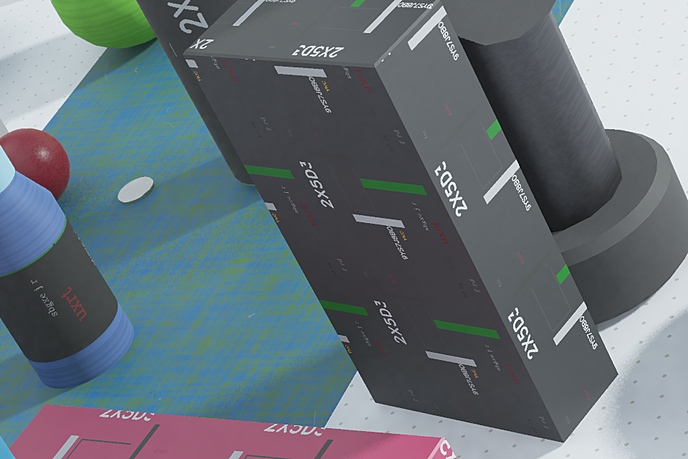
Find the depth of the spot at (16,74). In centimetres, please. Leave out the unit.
125.4
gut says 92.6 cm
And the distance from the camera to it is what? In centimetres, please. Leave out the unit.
125.4
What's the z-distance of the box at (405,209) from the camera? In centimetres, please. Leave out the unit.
77.4
